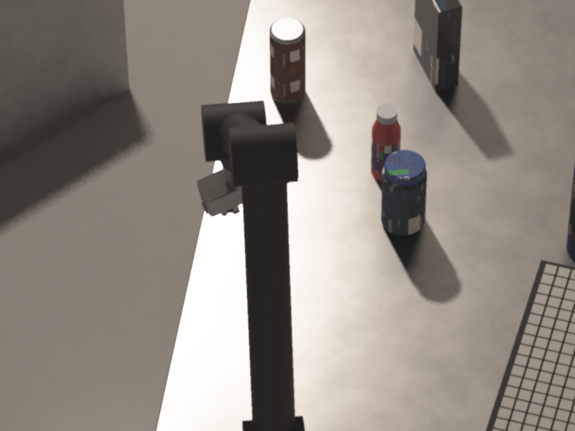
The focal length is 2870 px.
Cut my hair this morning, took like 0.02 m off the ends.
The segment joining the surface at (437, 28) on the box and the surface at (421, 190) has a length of 0.3 m.
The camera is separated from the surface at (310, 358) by 4 m.
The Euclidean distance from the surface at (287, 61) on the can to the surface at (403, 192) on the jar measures 0.3 m.
